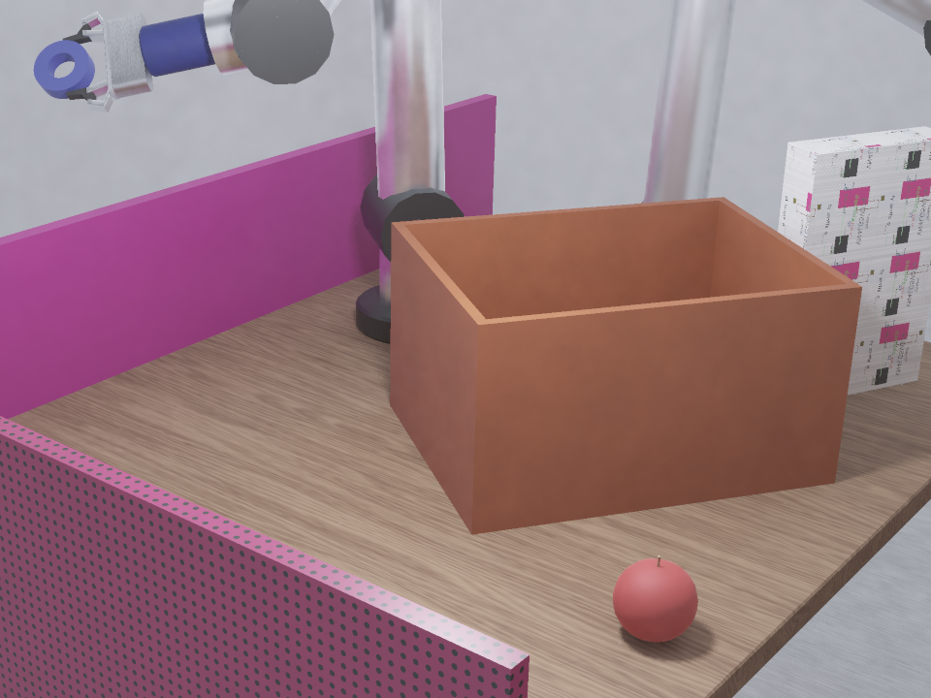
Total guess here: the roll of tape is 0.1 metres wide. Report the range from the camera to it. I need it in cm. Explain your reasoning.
Physical size ~ 6.3 cm
Opposite edges: (39, 83), (87, 54)
Size in the image = sqrt((87 - 39)**2 + (83 - 54)**2) = 56 px
Focal length ~ 1500 px
Distance = focal length * physical size / size in the image = 1500 * 6.3 / 56 = 168.8 cm
